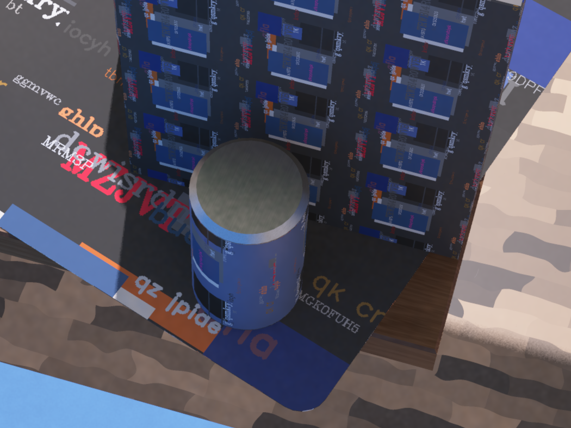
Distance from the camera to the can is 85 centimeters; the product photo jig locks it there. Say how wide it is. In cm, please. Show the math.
Distance = 85.0 cm (your figure)
Opposite edges: (190, 234), (305, 234)
Size in pixels = 305 - 190 = 115 px
Focal length: about 1860 px
Physical size = distance * size in pixels / focal length = 85.0 * 115 / 1860 = 5.3 cm
